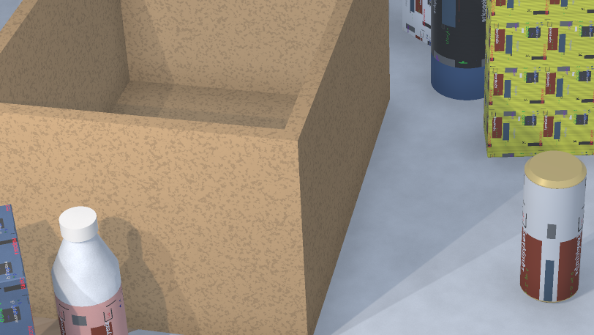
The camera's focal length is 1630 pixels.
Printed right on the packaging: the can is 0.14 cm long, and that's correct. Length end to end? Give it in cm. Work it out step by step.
0.14 cm can't be right, so I'll go by the picture.
Depth ≈ 142.4 cm
Edges: (549, 302), (556, 151)
Size in the image = √((556 - 549)² + (302 - 151)²) = 151 px
True size = depth · size in the image / focal length = 142.4 · 151 / 1630 = 13.2 cm
